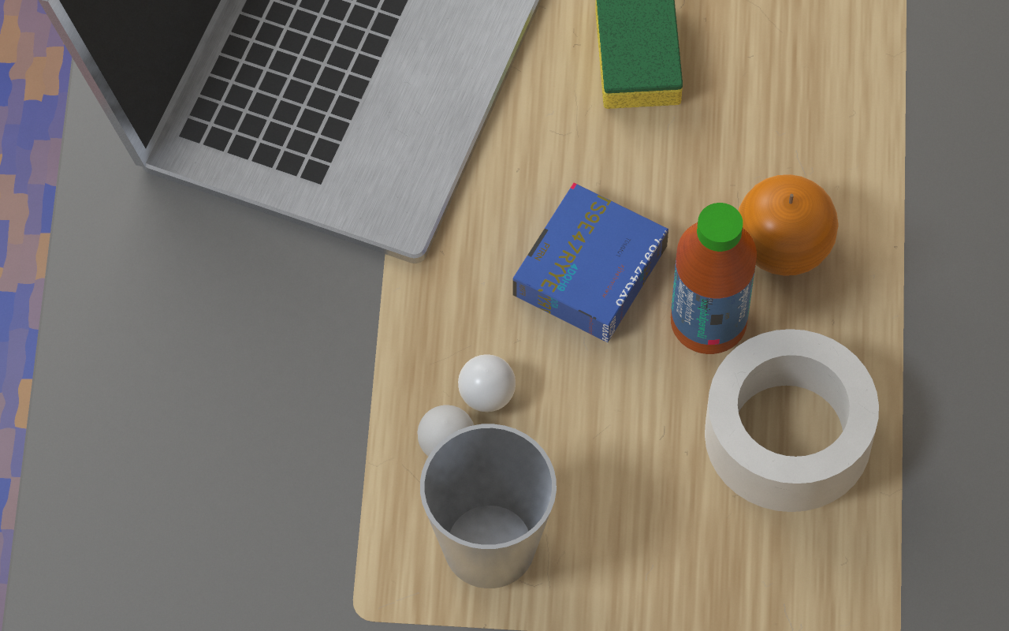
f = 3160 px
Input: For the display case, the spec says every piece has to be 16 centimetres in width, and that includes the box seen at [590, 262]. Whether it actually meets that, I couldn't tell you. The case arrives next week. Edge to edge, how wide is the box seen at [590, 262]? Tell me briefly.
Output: Width-wise, the box seen at [590, 262] comes in at 8 centimetres.
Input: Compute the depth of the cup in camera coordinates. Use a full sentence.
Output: Seen from the camera, the cup lies at a depth of 215 centimetres.
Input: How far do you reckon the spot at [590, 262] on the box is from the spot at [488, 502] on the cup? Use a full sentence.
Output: The segment joining the spot at [590, 262] on the box and the spot at [488, 502] on the cup has a length of 19 centimetres.
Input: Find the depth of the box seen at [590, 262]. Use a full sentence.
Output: The distance from the camera to the box seen at [590, 262] is 222 centimetres.
